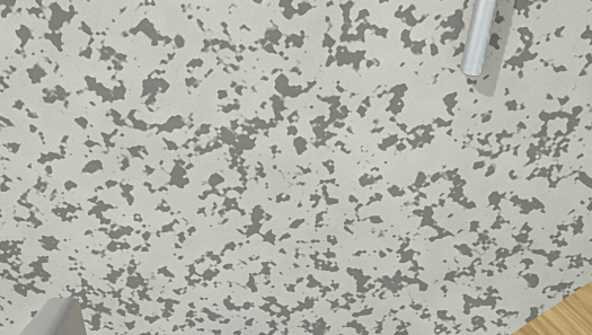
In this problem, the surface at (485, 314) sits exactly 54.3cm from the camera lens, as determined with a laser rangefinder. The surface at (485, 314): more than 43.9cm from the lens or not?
yep

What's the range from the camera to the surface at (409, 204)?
48.6cm

